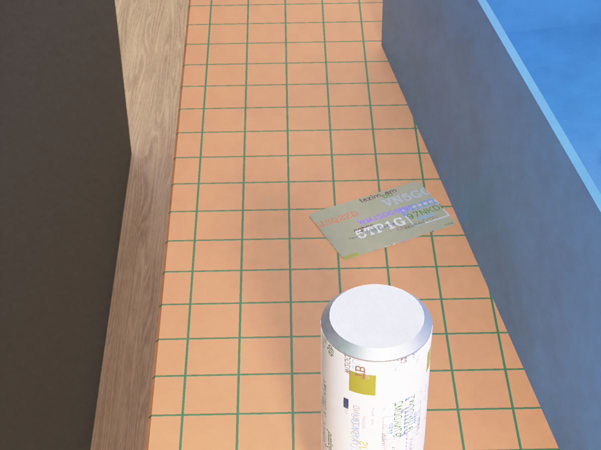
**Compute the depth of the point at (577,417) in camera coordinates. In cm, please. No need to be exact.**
70

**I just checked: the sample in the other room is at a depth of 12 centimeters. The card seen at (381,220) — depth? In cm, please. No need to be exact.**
90

